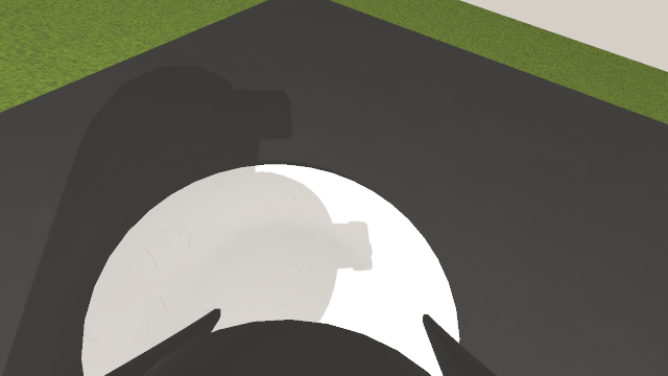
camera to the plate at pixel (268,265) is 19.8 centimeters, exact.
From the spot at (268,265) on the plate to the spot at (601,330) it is 21.7 centimeters.
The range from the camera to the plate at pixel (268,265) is 19.8 centimeters.
